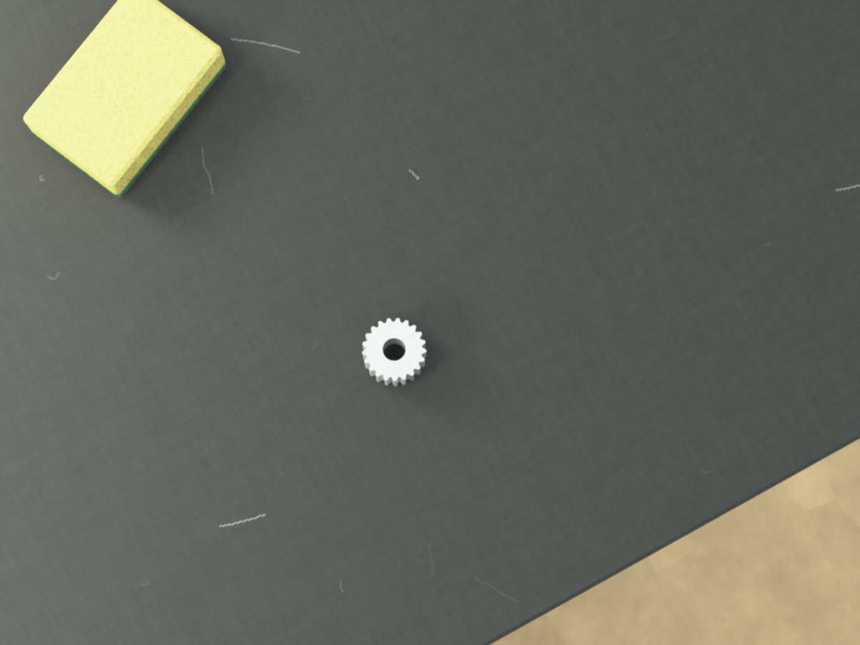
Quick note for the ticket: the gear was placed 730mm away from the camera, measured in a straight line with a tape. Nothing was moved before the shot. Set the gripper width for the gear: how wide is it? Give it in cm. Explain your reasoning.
Depth = 73.0 cm (as stated)
Edges: (362, 352), (425, 352)
Size in pixels = 425 - 362 = 63 px
Focal length ~ 1990 px
Actual size = depth * size in pixels / focal length = 73.0 * 63 / 1990 = 2.3 cm
